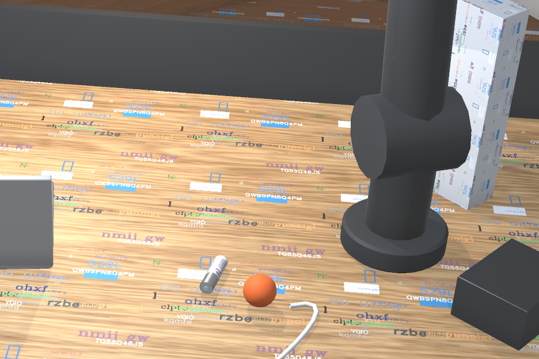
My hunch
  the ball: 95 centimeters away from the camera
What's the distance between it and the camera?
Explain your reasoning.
Real size: about 4.2 cm
Endpoints: (243, 290), (276, 290)
Size in pixels = 276 - 243 = 33 px
Focal length: about 1340 px
Depth = focal length * real size / size in pixels = 1340 * 4.2 / 33 = 170.5 cm
